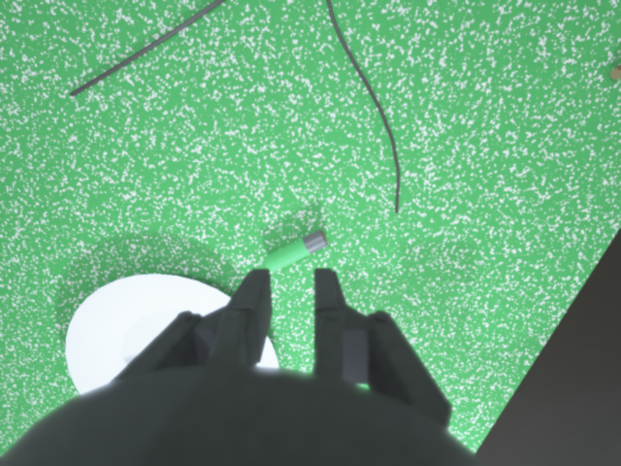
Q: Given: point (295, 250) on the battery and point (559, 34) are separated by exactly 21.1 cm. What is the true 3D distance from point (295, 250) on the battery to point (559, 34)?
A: 21.1 cm
